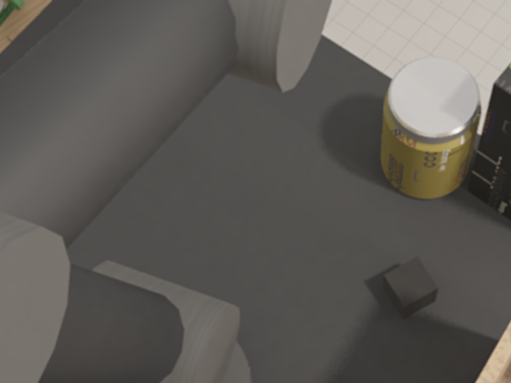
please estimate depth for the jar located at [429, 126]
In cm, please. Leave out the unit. 79.9
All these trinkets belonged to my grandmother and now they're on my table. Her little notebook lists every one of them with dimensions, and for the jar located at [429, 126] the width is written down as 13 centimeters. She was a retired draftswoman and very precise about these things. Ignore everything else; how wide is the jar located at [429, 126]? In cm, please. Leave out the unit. 13
